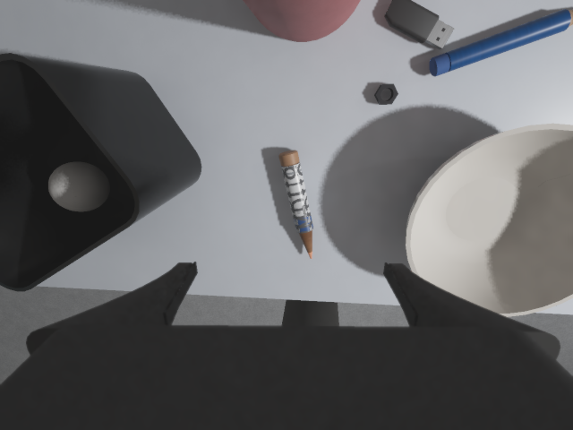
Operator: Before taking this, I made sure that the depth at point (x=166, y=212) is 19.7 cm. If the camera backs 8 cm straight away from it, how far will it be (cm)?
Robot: Going by the figure you gave, it's 27.7 cm.
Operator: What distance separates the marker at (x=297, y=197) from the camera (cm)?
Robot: The camera is separated from the marker at (x=297, y=197) by 16.9 cm.
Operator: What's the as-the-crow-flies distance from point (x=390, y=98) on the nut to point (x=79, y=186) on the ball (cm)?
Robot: The vector from point (x=390, y=98) on the nut to point (x=79, y=186) on the ball has a length of 18.3 cm.
